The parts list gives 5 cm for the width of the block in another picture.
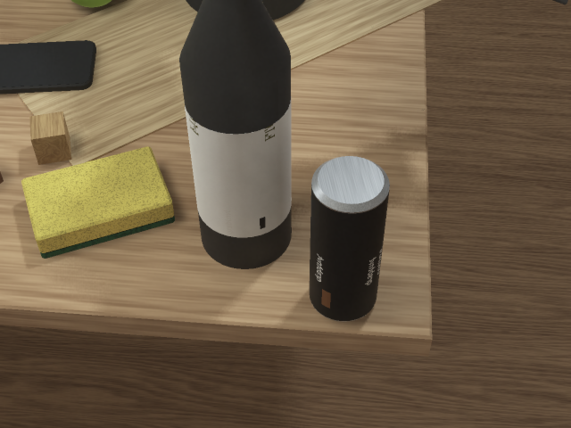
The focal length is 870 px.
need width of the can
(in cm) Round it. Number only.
5
